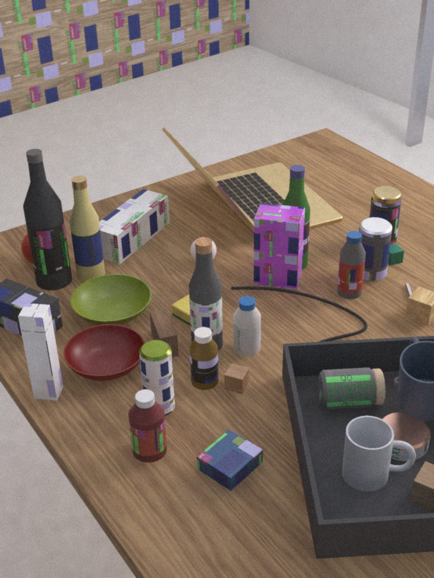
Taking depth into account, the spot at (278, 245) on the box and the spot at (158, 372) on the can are 0.44 meters apart.
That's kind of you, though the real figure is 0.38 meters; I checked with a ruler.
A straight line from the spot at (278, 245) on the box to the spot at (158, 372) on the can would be 0.38 meters long.
